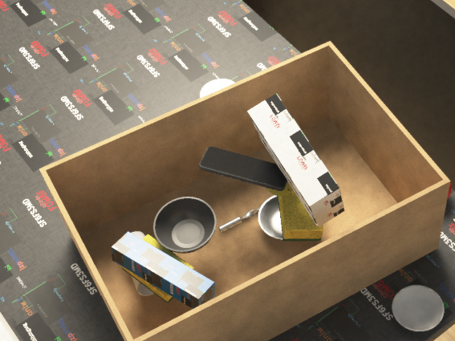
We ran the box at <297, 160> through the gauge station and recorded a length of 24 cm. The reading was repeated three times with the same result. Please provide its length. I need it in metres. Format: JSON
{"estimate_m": 0.24}
